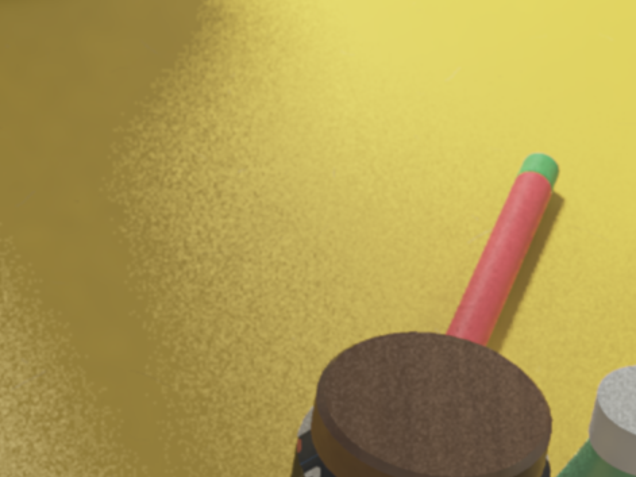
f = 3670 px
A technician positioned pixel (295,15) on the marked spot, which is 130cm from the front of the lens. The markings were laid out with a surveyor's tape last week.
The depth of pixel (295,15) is 130cm.
